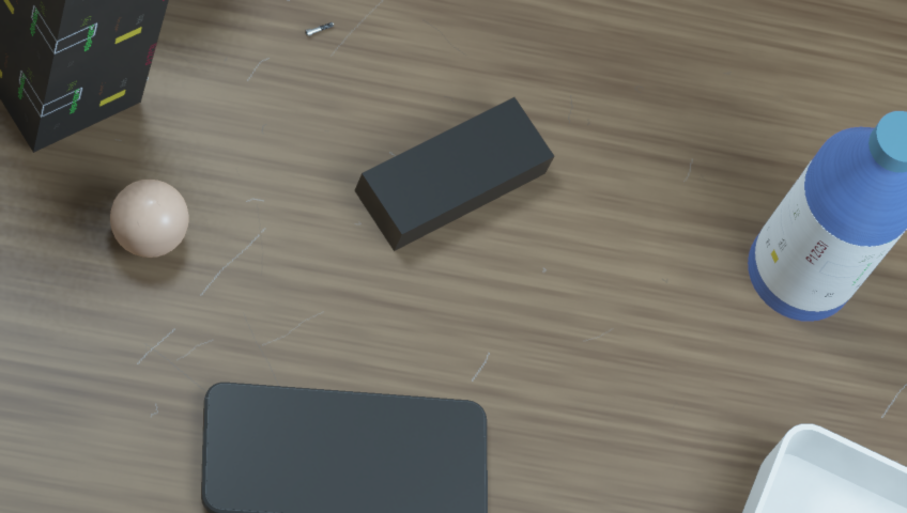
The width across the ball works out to 0.04 meters.
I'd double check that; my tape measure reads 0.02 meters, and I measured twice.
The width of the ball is 0.02 meters.
